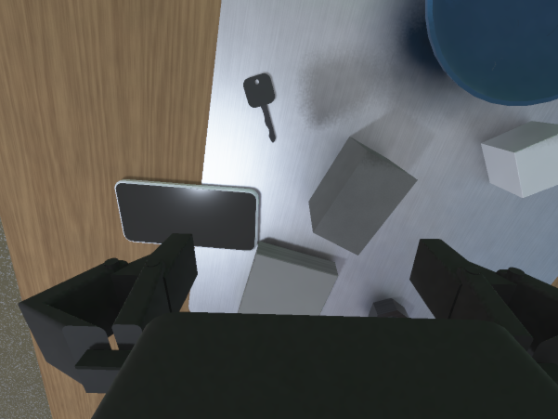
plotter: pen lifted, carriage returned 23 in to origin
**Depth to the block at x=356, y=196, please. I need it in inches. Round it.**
8 in

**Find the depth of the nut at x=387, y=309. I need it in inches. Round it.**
12 in

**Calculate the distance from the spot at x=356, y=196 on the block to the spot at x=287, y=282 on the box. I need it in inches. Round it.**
5 in

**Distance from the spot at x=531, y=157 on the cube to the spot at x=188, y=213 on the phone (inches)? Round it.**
12 in

